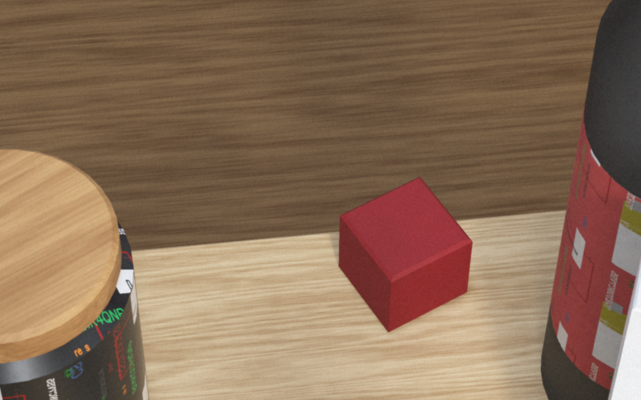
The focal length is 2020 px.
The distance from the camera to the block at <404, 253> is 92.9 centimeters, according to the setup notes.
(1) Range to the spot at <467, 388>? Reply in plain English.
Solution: 93.8 centimeters from the camera.
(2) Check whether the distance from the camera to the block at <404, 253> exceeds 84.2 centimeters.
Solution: yes
